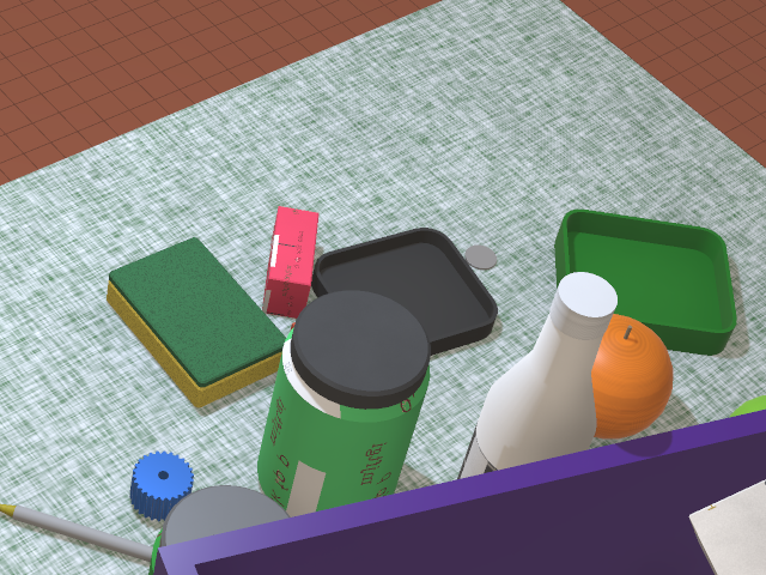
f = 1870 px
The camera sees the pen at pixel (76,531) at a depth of 104.1 cm.
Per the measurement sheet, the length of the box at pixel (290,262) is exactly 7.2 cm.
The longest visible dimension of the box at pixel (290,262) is 7.2 cm.
